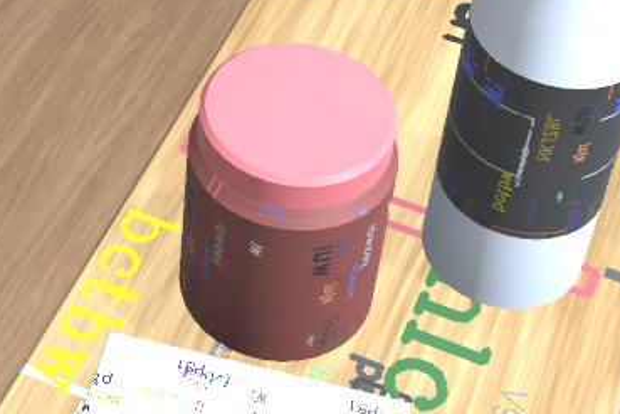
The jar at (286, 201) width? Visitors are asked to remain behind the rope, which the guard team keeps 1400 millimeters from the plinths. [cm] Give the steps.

Depth ≈ 55.9 cm
Endpoints: (185, 192), (389, 211)
Span in the image = √((389 − 185)² + (211 − 192)²) = 205 px
Focal length ≈ 1680 px
Physical span = depth × span in the image ÷ focal length = 55.9 × 205 ÷ 1680 = 6.8 cm
